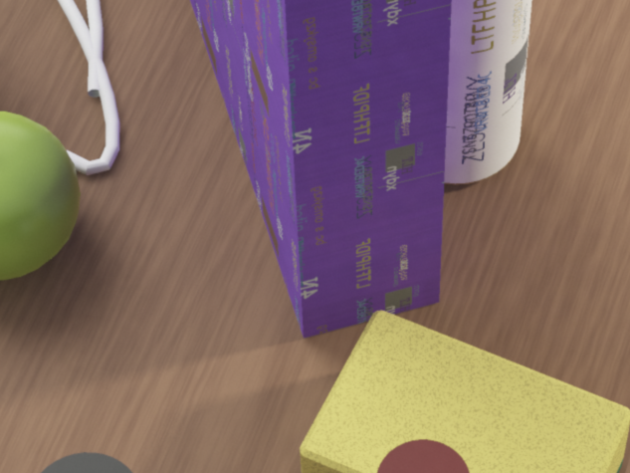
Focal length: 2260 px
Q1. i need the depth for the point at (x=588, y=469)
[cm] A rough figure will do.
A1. Around 80 centimetres.

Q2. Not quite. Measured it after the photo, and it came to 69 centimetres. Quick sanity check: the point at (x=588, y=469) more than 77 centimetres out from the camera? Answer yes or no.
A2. No

